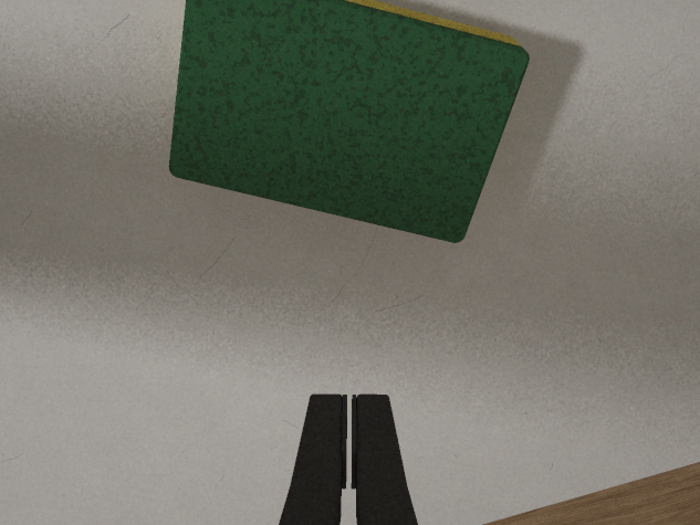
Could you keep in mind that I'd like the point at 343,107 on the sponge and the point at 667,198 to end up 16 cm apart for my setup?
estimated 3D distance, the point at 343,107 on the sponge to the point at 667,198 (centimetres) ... 13
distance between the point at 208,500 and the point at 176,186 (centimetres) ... 17.7
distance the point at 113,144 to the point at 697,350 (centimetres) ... 25.5
